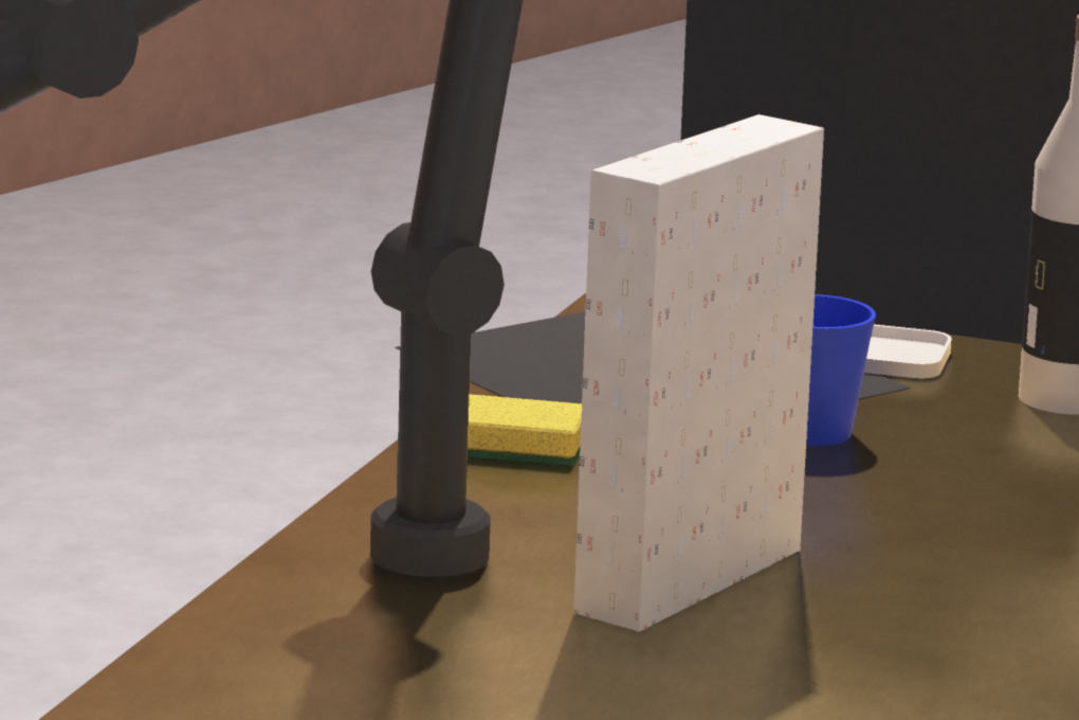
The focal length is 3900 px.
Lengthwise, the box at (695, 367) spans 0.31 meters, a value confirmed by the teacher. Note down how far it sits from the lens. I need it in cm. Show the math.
Actual span = 31.0 cm, as given
Endpoints: (681, 609), (708, 131)
Span in the image = sqrt((708 - 681)**2 + (609 - 131)**2) = 479 px
Distance = focal length * actual span / span in the image = 3900 * 31.0 / 479 = 252.4 cm
